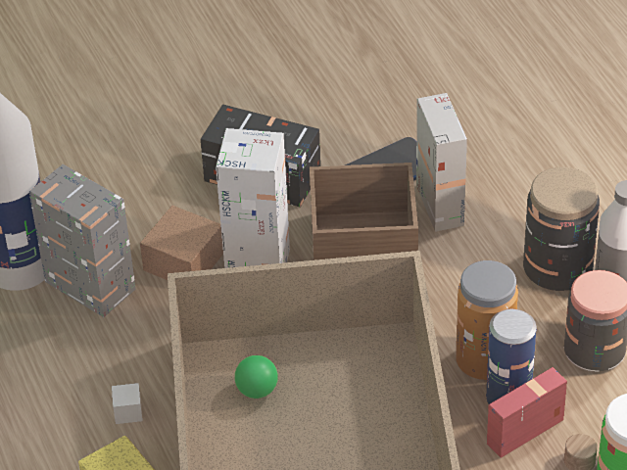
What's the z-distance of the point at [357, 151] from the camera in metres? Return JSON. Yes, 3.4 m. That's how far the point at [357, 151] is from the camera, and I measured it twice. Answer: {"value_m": 3.4}
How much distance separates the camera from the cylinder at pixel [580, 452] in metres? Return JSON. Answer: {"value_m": 2.91}
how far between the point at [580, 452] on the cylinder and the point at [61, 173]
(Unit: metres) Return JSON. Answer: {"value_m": 0.87}
